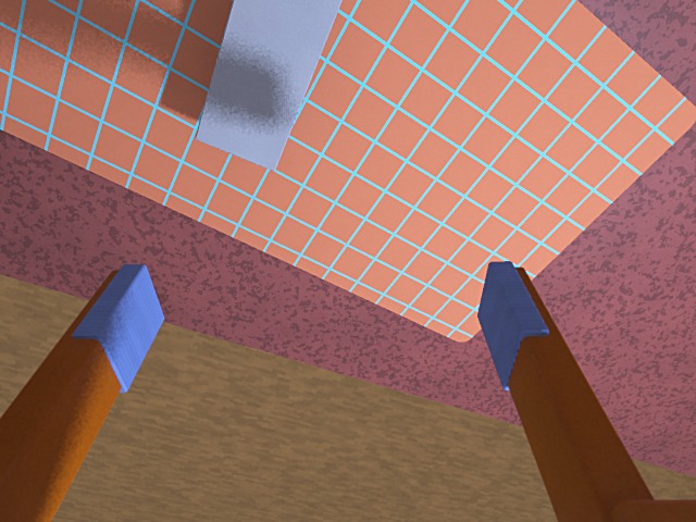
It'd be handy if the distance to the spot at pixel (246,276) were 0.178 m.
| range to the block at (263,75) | 0.2 m. |
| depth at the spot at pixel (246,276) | 0.312 m. |
